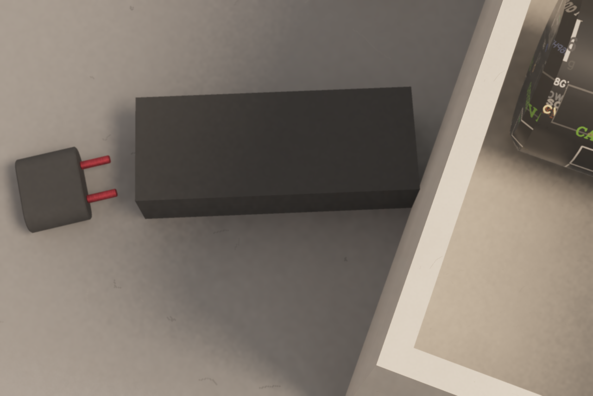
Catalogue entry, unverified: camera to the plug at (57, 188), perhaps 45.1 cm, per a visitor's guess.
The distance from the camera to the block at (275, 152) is 46.7 cm.
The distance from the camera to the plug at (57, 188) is 47.7 cm.
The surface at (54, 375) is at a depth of 46.8 cm.
